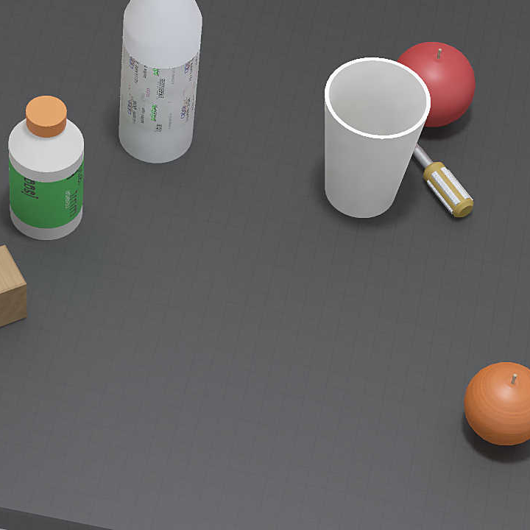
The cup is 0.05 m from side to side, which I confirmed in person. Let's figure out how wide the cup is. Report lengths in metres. 0.05
